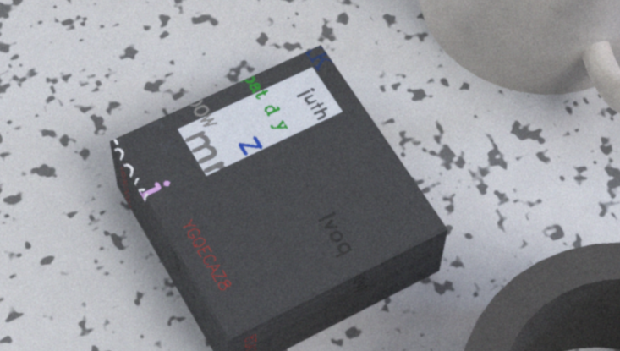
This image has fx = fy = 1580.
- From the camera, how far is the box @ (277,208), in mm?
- The distance from the camera to the box @ (277,208) is 475 millimeters.
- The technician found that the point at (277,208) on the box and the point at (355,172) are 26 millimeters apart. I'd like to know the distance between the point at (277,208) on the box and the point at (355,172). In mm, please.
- Measured in 3D, the distance from the point at (277,208) on the box to the point at (355,172) is 26 millimeters.
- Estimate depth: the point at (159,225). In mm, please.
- The range from the camera to the point at (159,225) is 458 millimeters.
